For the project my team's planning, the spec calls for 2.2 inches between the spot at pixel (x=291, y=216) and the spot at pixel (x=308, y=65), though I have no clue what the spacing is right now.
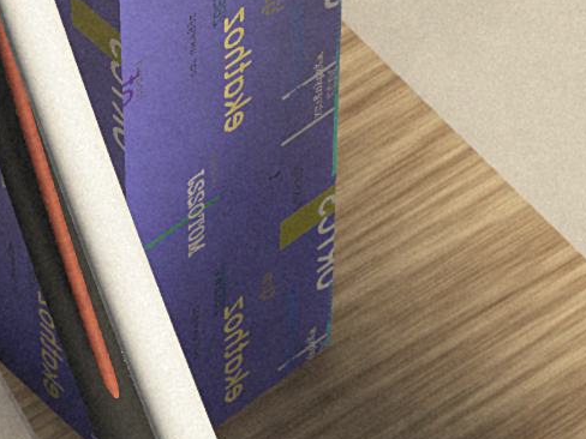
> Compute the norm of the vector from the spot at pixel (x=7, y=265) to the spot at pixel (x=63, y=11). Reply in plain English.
Estimated: 5.2 inches.
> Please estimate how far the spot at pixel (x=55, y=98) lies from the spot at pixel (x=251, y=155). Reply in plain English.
I get 8.8 inches.
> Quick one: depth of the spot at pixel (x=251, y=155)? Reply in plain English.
Depth: 40.9 inches.
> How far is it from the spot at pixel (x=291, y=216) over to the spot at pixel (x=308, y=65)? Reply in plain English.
Estimated: 2.3 inches.
